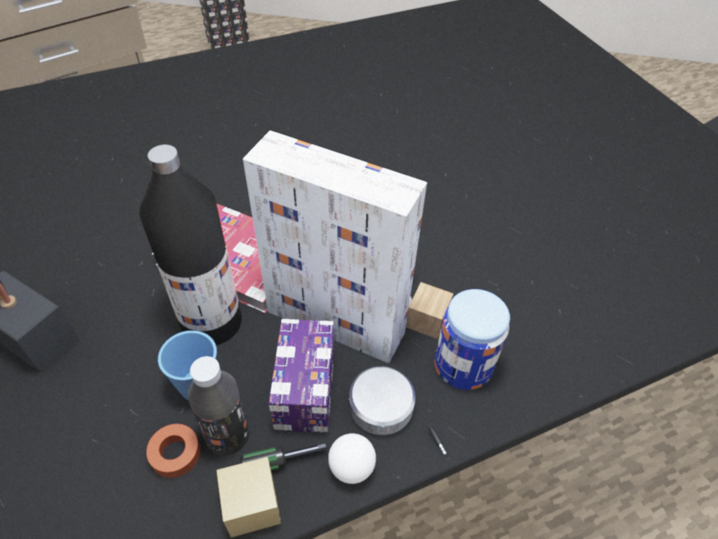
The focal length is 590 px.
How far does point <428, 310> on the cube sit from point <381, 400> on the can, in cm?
About 15 cm.
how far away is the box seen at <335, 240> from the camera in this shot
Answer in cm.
Around 68.5 cm.
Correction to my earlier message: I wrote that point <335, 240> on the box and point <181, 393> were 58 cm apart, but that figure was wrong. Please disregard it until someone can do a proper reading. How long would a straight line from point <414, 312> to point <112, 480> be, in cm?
I get 44 cm.
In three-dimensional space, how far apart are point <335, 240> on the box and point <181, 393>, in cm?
Around 29.7 cm.
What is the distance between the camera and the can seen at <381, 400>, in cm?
Close to 75.2 cm.
